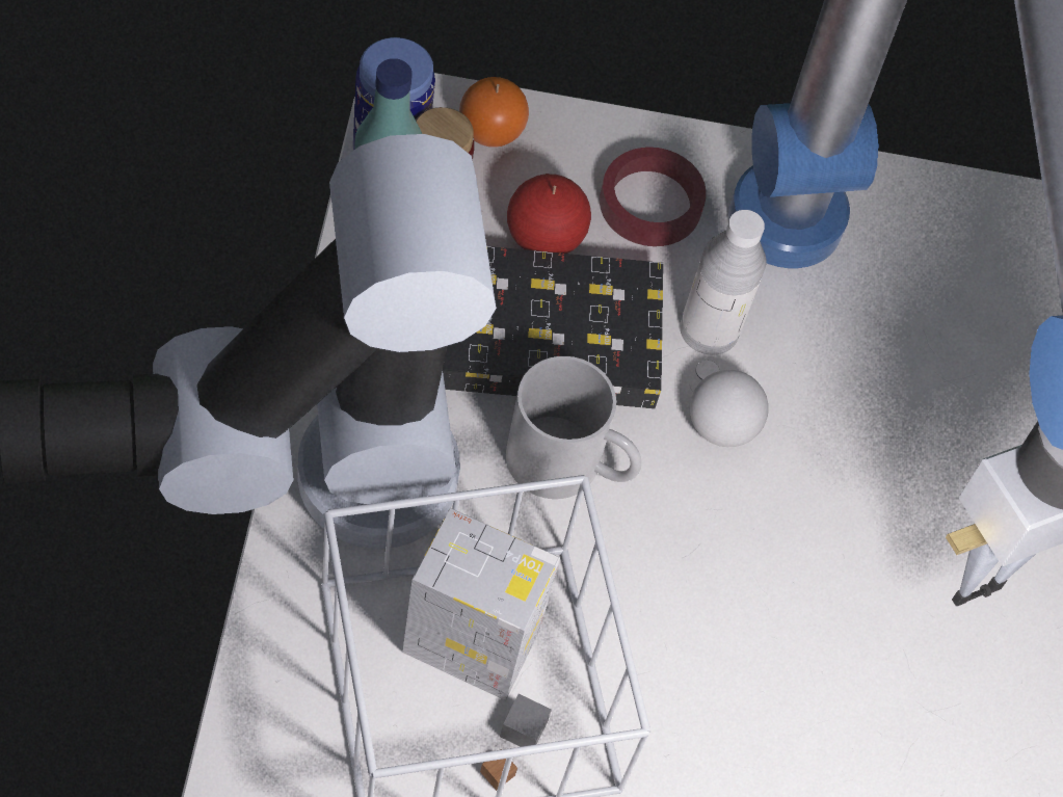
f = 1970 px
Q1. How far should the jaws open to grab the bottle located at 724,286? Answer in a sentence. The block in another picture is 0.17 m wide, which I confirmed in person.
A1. Width-wise, the bottle located at 724,286 comes in at 0.05 m.

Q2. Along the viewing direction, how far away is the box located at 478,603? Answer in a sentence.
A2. Along the camera's viewing axis, the box located at 478,603 is 1.5 m out.

